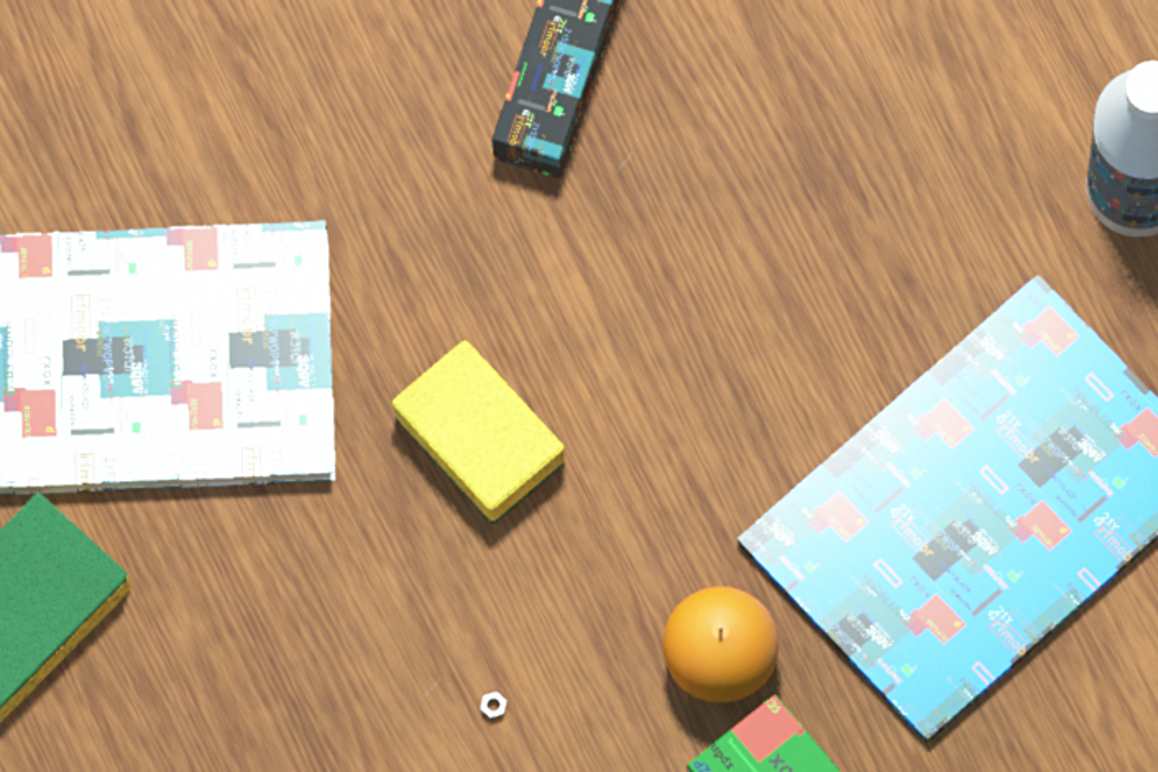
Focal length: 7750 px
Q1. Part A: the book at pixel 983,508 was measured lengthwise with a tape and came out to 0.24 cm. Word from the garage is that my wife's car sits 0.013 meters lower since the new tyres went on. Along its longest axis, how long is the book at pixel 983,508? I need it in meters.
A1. It looks closer to 0.24 meters, so I'd double-check that 0.24 cm.

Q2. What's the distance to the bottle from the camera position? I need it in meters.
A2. 4.45 meters

